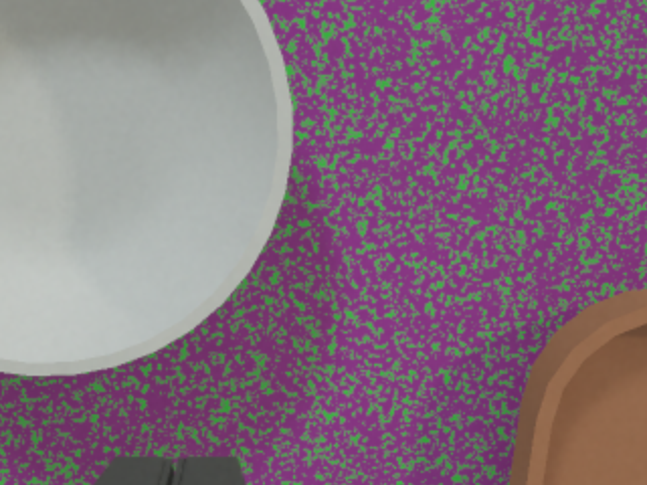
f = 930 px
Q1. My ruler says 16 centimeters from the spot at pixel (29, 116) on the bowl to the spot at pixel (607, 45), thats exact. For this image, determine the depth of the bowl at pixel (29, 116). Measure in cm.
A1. 25 centimeters

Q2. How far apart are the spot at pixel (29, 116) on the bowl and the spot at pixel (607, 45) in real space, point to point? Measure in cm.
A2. 16 centimeters

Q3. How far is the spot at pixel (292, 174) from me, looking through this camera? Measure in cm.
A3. 26.3 centimeters

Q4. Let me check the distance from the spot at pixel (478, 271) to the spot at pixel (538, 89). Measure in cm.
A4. 5.4 centimeters

